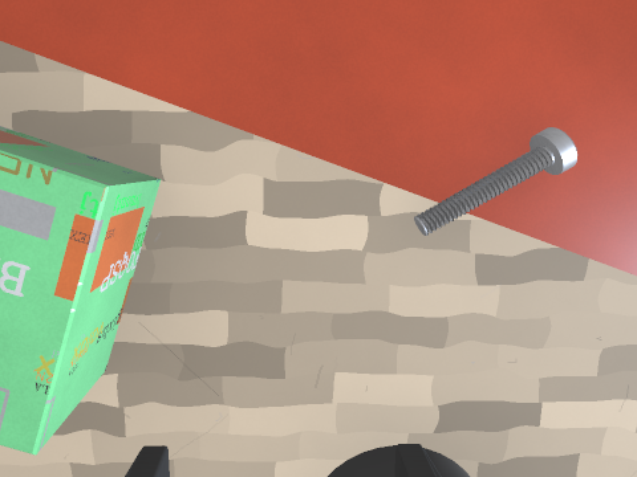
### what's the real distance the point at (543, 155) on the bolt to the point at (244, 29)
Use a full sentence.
The vector from the point at (543, 155) on the bolt to the point at (244, 29) has a length of 10.6cm.

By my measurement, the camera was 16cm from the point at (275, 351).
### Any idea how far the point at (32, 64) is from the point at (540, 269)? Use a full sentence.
Taking depth into account, the point at (32, 64) and the point at (540, 269) are 18.7cm apart.

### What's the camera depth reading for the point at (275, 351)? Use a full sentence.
The point at (275, 351) has a depth from the camera of 16cm.

